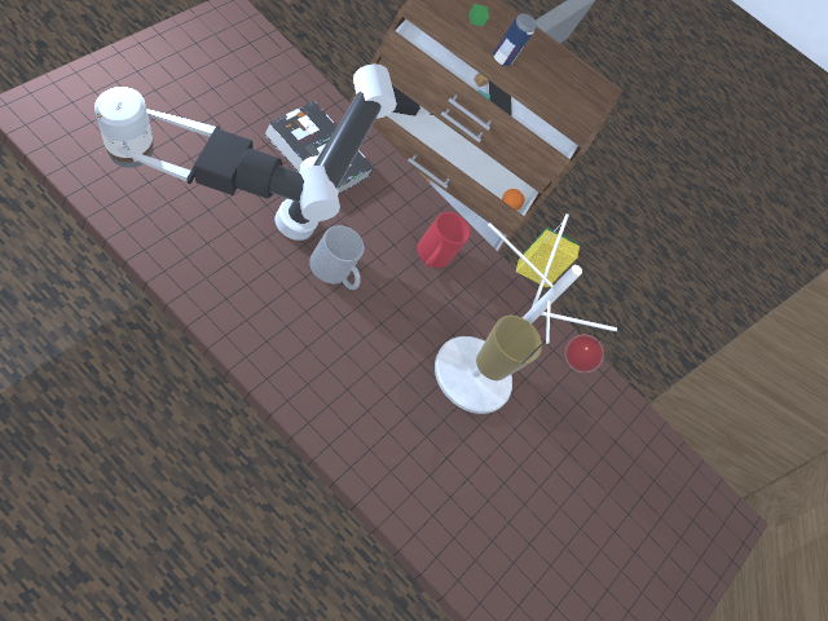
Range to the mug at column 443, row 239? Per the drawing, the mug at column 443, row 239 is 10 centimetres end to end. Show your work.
Physical size ~ 10.0 cm, as given
Endpoints: (425, 262), (461, 217)
Apparent size = sqrt((461 - 425)**2 + (262 - 217)**2) = 58 px
Focal length ~ 1090 px
Depth = focal length * physical size / apparent size = 1090 * 10.0 / 58 = 187.9 cm
